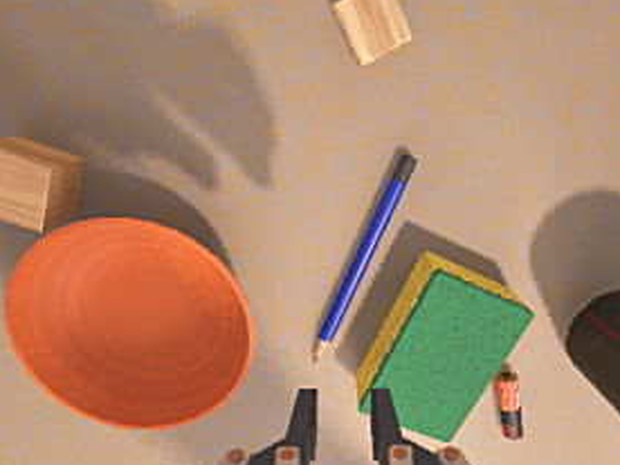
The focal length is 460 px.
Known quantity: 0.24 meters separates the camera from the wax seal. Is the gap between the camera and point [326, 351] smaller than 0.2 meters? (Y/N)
N

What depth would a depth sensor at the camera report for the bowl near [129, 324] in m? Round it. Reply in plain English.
In camera coordinates, the bowl near [129, 324] has a depth of 0.29 meters.

